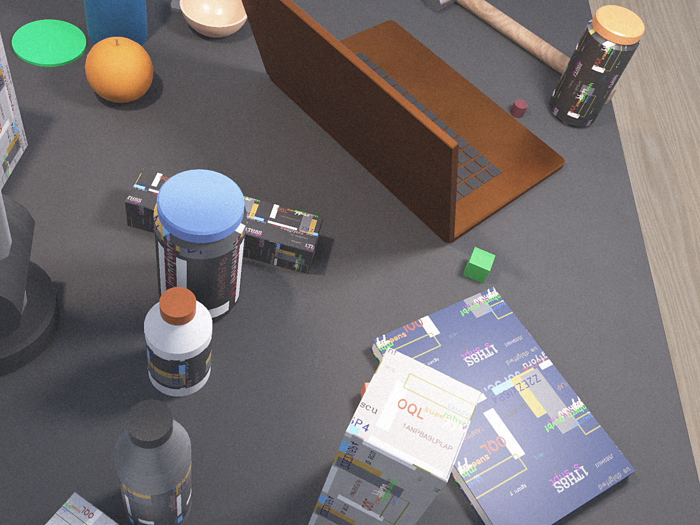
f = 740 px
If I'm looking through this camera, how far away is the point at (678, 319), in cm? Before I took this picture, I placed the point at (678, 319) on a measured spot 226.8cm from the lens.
226.8
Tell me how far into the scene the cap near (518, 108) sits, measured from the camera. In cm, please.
121.6
